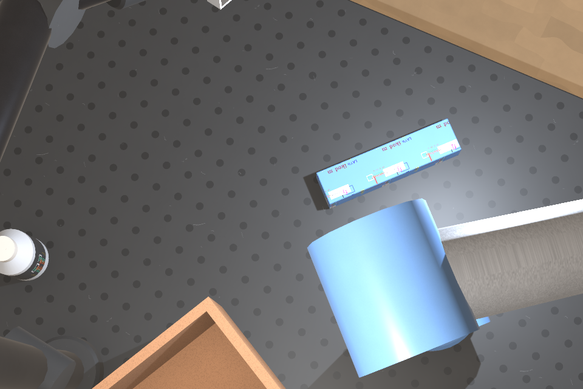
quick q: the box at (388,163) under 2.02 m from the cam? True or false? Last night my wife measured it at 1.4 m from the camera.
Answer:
true
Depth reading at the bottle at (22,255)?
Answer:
1.34 m
